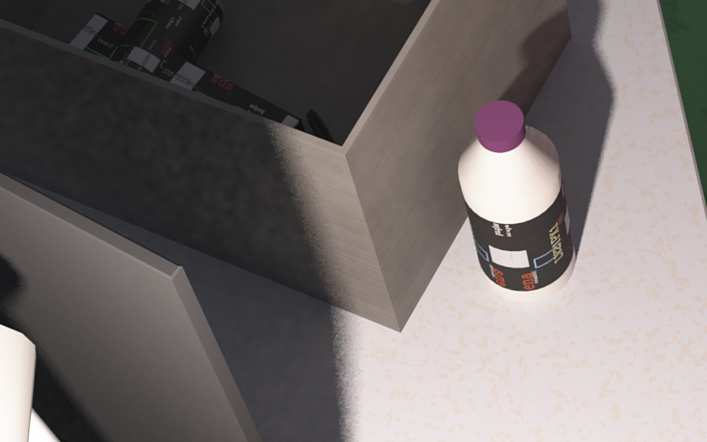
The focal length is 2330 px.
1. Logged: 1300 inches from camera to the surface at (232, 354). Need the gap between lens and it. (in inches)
I think there's been a mix-up: it looks like 61.5 inches, not 1300 inches.
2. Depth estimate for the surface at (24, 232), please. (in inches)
43.4 inches, roughly.
